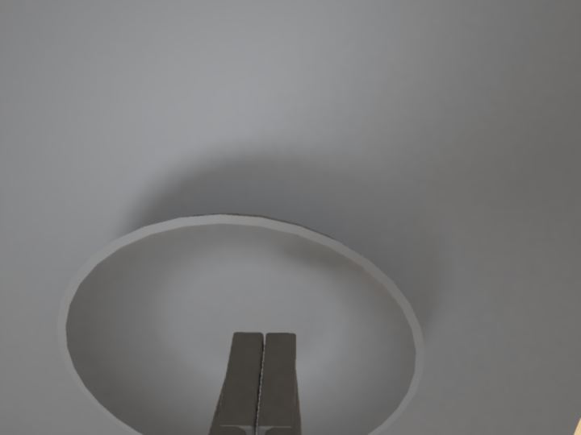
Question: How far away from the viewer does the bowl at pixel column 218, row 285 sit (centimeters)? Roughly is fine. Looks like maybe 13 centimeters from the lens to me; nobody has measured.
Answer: Approx. 16 centimeters.

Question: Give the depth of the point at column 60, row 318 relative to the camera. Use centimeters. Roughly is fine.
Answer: Approx. 13 centimeters.

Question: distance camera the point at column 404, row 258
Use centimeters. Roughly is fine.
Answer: Approx. 15 centimeters.

